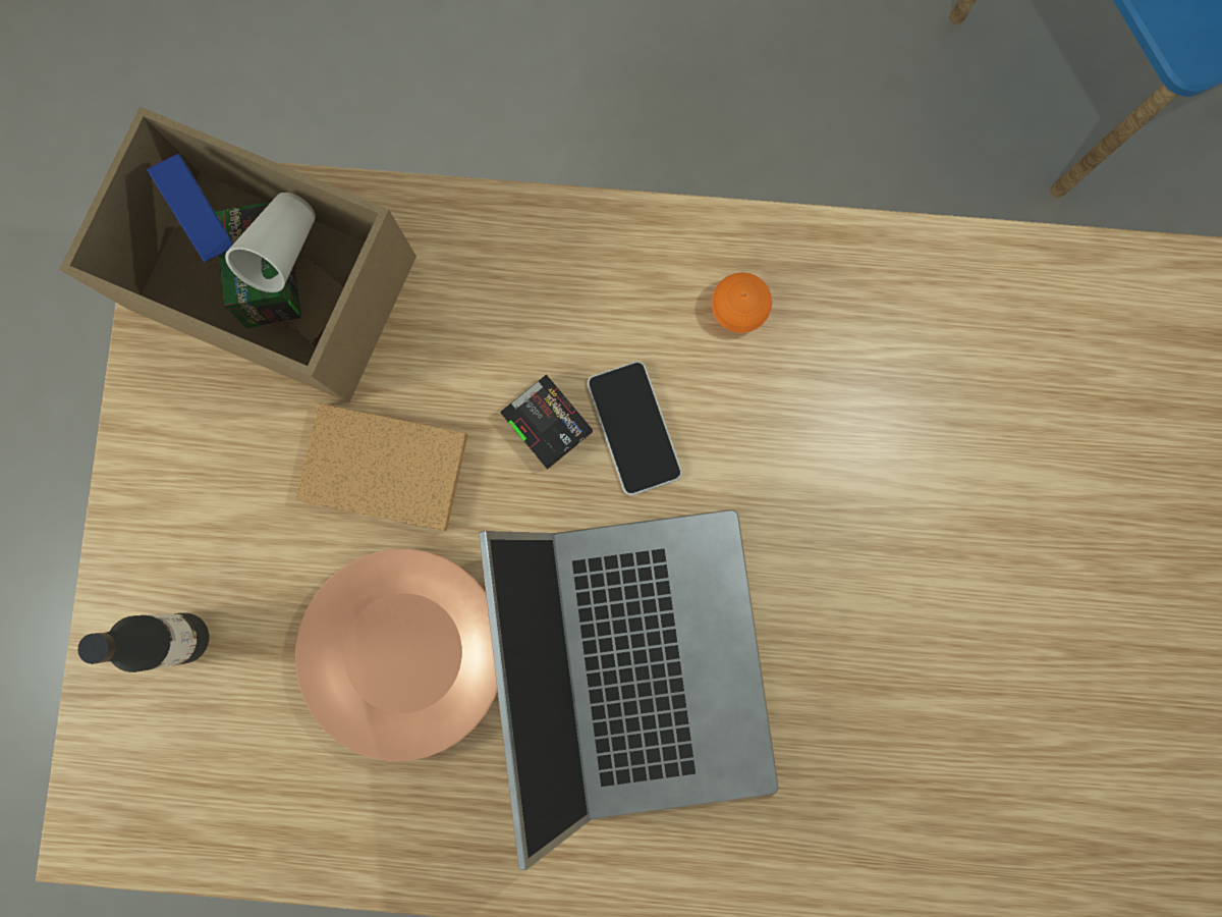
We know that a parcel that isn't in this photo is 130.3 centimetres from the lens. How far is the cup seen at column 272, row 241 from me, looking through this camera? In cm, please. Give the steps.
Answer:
Physical span ≈ 11.3 cm
Opposite edges: (243, 282), (310, 206)
Span in the image = √((310 − 243)² + (282 − 206)²) = 101 px
Focal length ≈ 1100 px
Distance from the camera = focal length × physical span / span in the image = 1100 × 11.3 / 101 = 123.1 cm
